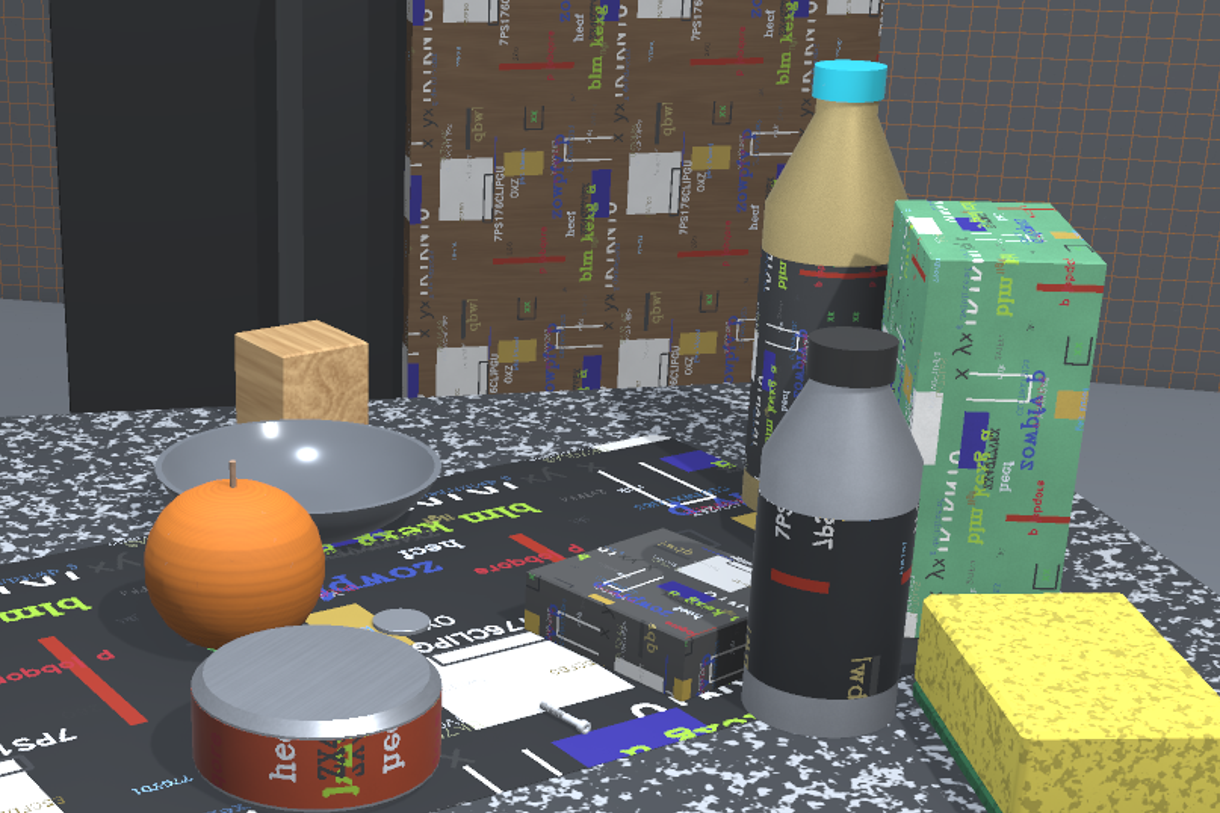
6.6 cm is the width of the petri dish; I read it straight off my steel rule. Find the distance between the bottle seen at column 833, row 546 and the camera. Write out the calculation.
Real span ≈ 5.3 cm
Opposite edges: (755, 523), (913, 540)
Span in pixels = √((913 - 755)² + (540 - 523)²) = 159 px
Focal length ≈ 2090 px
Distance from the camera = focal length · real span / span in pixels = 2090 · 5.3 / 159 = 69.7 cm
